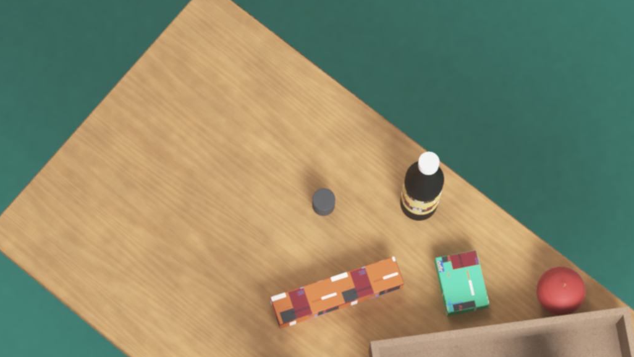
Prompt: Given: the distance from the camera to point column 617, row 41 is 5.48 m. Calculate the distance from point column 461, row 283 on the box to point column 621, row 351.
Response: 0.38 m.

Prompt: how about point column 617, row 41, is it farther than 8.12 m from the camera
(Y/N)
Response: N.

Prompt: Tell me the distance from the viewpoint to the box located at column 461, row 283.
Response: 4.2 m.

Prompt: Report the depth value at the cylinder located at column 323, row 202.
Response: 4.23 m.

